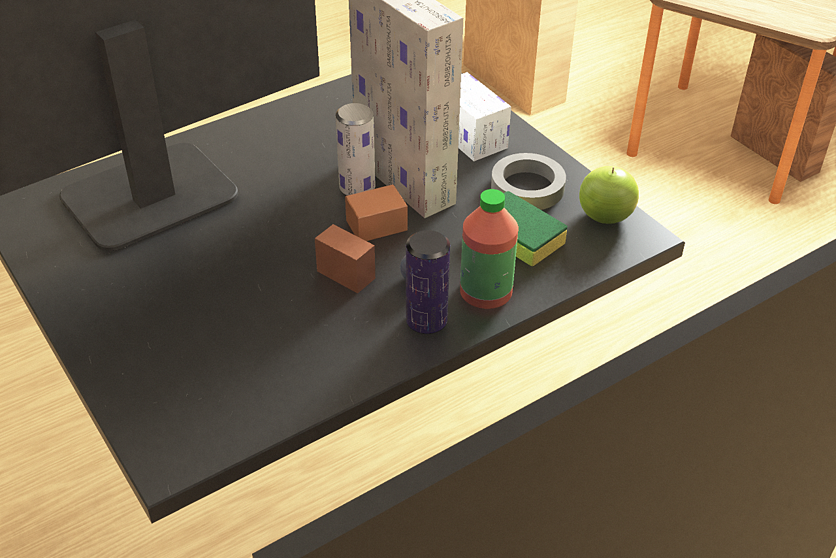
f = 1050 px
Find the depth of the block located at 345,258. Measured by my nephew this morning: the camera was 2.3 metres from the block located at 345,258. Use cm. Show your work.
Depth = 230.0 cm (as stated)
No estimate is needed, so the answer is 230.0 cm.
